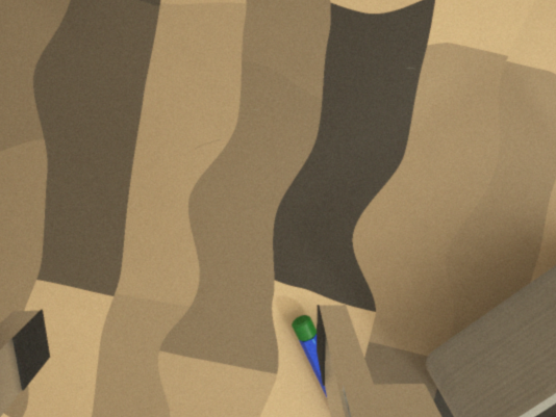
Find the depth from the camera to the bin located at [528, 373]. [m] 0.201 m
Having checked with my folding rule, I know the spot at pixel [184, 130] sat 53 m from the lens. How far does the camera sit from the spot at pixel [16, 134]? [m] 0.222 m
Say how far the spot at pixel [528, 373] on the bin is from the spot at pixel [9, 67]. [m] 0.257 m
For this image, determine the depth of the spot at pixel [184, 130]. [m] It looks closer to 0.223 m, so I'd double-check that 53 m.
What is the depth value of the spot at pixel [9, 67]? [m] 0.215 m
